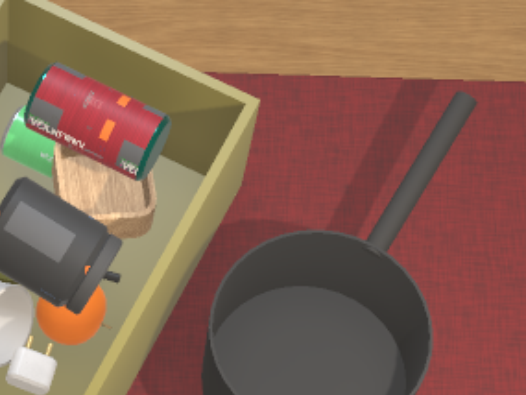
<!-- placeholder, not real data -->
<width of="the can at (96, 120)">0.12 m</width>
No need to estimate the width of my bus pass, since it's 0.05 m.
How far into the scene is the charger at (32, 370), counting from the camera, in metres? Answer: Around 2.2 m.
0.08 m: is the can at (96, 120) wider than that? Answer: Nope.
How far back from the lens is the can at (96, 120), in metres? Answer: It's about 2.18 m away.
